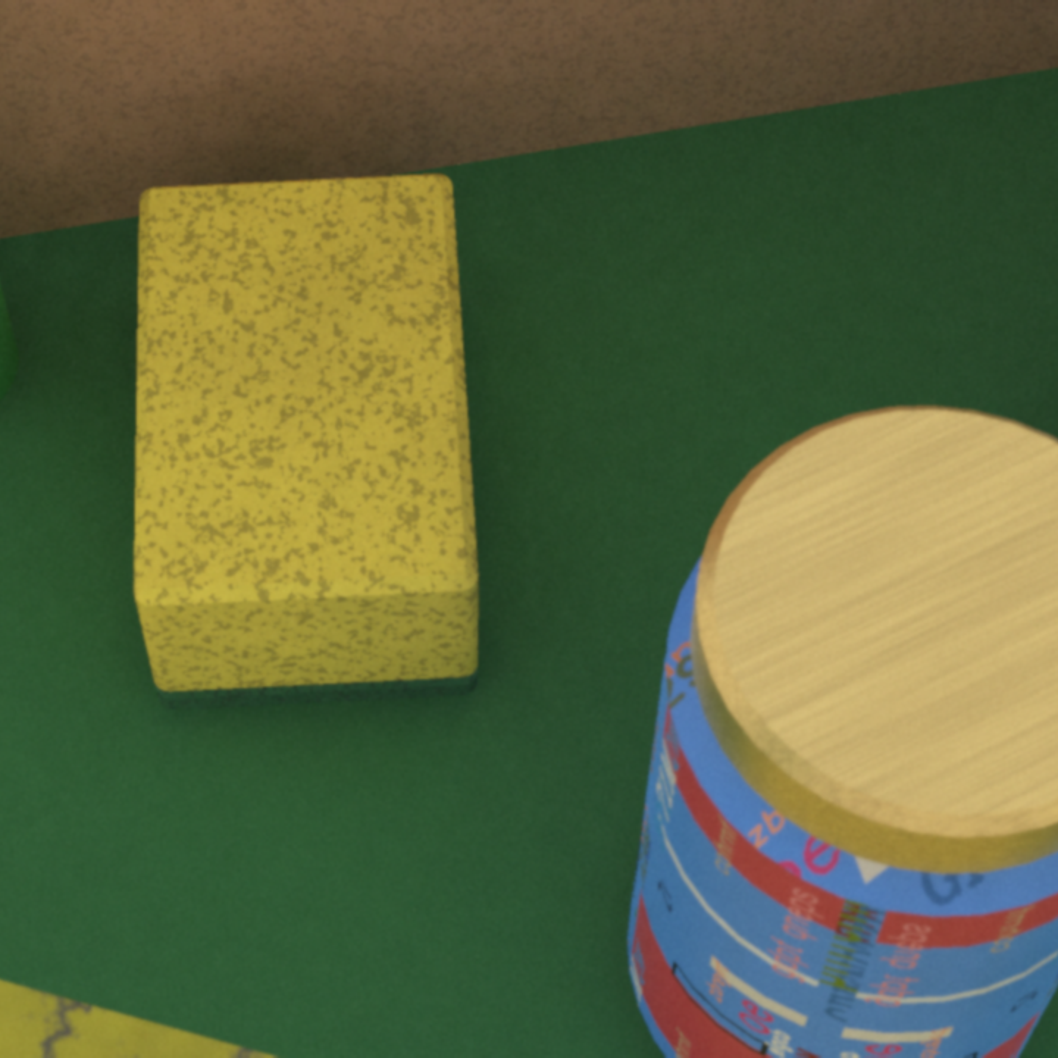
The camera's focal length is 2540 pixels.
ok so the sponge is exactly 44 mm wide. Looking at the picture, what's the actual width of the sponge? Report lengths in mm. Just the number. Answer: 44
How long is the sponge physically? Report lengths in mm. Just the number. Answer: 74
